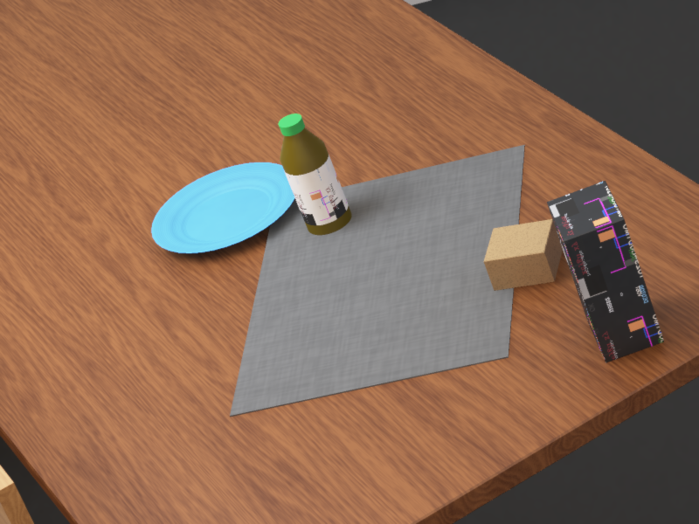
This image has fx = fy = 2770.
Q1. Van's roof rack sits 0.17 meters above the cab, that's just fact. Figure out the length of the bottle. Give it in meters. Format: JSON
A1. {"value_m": 0.16}

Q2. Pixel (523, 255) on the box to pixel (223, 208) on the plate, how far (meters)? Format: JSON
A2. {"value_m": 0.54}

